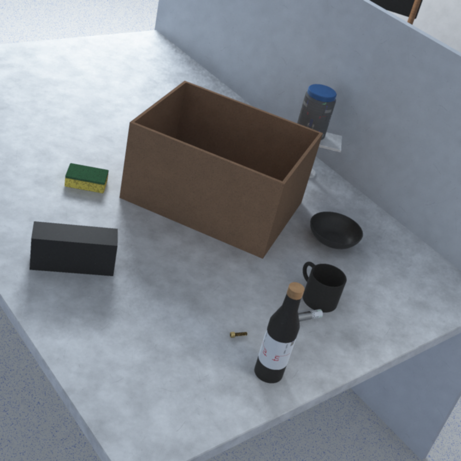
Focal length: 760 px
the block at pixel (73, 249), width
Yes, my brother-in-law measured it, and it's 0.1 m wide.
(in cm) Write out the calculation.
True size ~ 10.0 cm (given)
No estimate is needed, so the answer is 10.0 cm.
